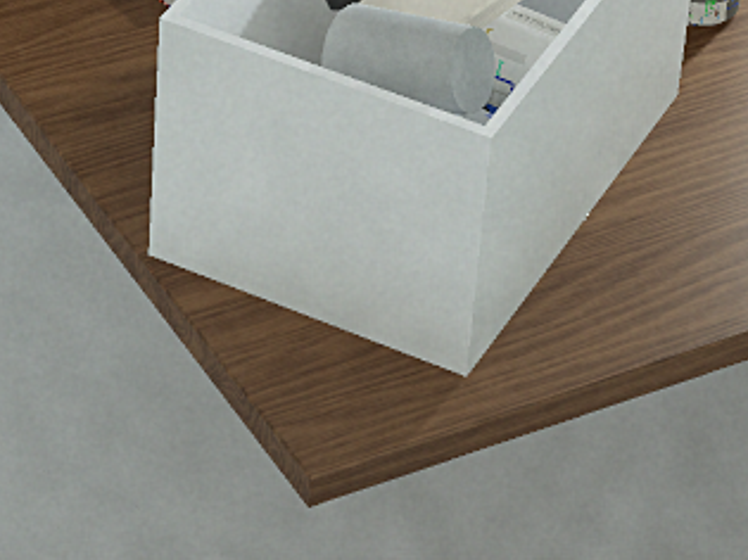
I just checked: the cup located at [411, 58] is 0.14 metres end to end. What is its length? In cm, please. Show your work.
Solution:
Actual size ≈ 14.0 cm (given)
So the length is 14.0 cm.
